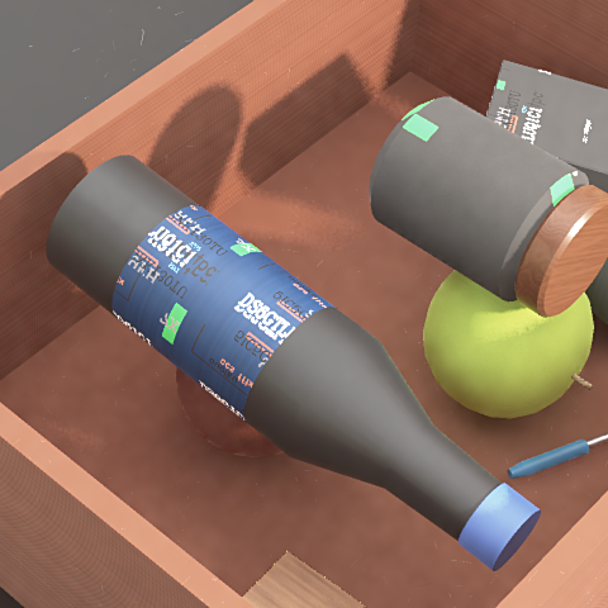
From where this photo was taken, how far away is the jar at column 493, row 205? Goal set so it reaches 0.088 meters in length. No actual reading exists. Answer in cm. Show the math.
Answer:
Real size ~ 10.9 cm
Endpoints: (385, 141), (600, 270)
Size in the image = sqrt((600 - 385)**2 + (270 - 141)**2) = 251 px
Focal length ~ 1730 px
Distance from the camera = focal length * real size / size in the image = 1730 * 10.9 / 251 = 75.1 cm
